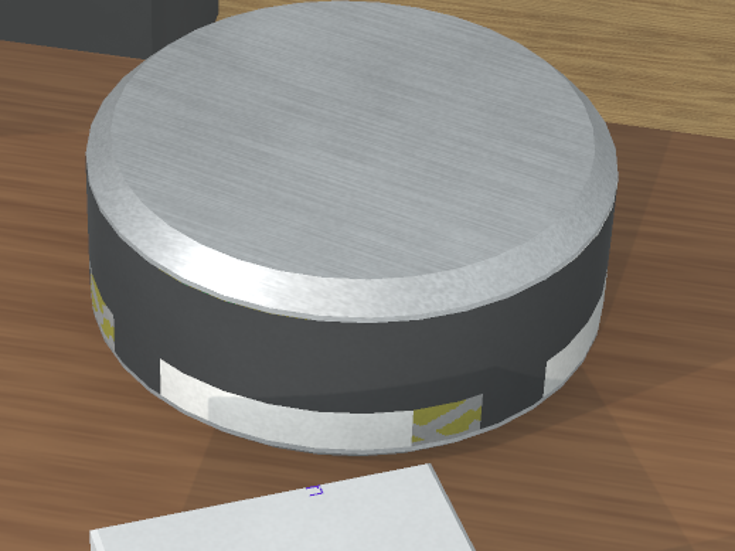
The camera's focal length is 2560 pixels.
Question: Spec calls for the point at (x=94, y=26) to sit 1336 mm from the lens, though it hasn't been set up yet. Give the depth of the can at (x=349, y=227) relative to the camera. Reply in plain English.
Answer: Along the camera's viewing axis, the can at (x=349, y=227) is 387 mm out.

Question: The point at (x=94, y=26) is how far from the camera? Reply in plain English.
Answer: Relative to the camera, the point at (x=94, y=26) sits at a depth of 1678 mm.

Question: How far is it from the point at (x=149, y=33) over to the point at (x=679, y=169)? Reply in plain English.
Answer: Between the point at (x=149, y=33) and the point at (x=679, y=169), the distance is 1235 mm.

